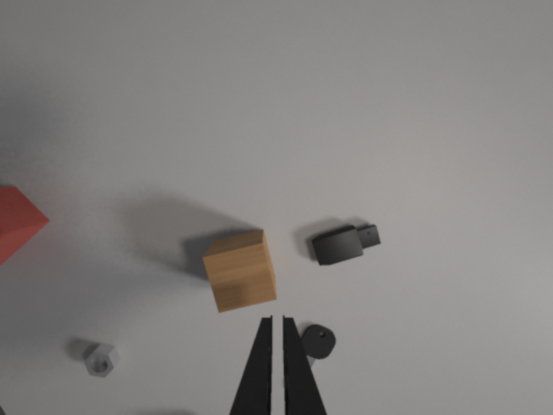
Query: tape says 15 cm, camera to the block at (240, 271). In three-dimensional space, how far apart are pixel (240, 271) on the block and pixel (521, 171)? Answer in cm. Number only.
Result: 18
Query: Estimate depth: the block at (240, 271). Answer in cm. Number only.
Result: 15
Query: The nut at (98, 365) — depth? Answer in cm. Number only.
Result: 19
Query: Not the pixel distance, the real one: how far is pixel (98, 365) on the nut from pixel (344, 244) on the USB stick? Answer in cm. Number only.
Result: 17
